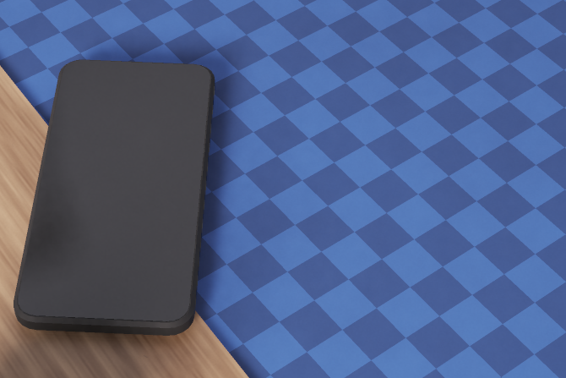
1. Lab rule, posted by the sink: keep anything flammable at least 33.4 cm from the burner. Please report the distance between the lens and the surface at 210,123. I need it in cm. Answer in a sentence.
Along the camera's viewing axis, the surface at 210,123 is 57.5 cm out.
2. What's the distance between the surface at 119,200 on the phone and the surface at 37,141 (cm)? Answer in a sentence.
A straight line from the surface at 119,200 on the phone to the surface at 37,141 would be 5.7 cm long.
